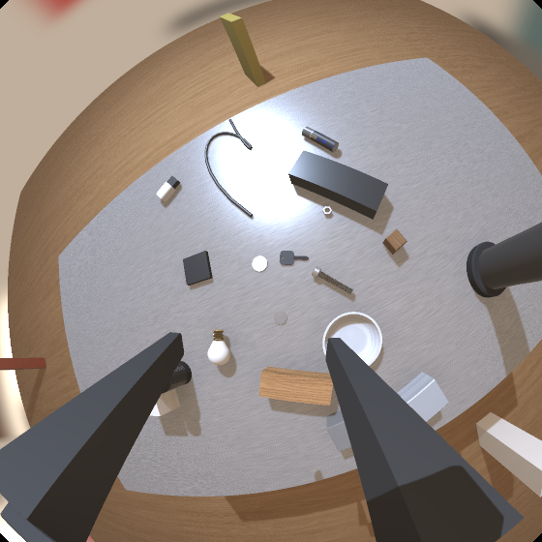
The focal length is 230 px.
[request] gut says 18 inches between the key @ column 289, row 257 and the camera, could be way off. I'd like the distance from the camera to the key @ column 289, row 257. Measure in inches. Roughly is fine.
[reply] It's about 14 inches away.
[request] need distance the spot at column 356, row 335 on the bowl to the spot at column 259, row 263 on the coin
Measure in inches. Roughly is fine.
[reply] Close to 7 inches.
